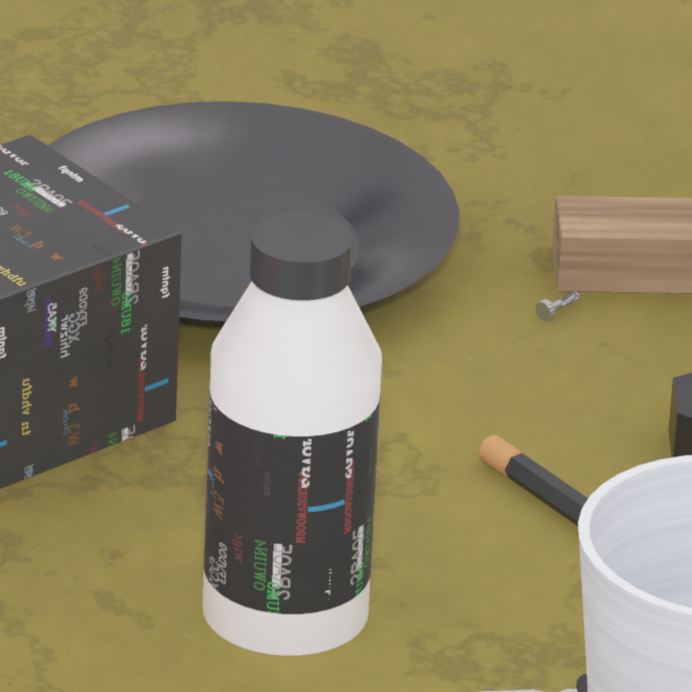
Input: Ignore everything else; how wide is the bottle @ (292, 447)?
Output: 0.05m.
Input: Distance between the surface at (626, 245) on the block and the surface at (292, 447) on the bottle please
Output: 0.26m.
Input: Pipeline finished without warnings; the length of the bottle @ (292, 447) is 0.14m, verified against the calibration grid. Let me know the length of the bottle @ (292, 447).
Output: 0.14m.
